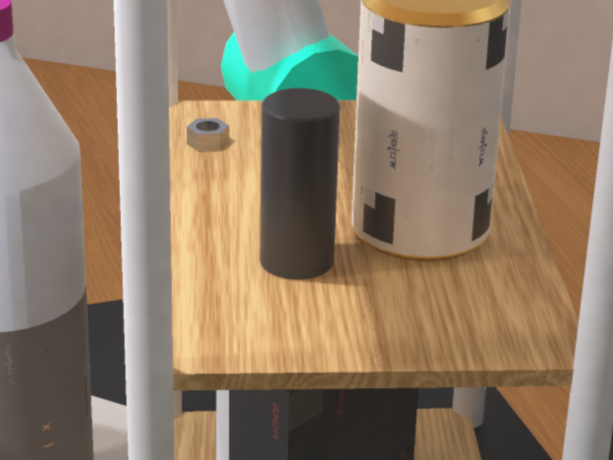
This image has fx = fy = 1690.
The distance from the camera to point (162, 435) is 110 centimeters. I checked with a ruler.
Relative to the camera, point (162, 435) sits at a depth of 110 centimeters.
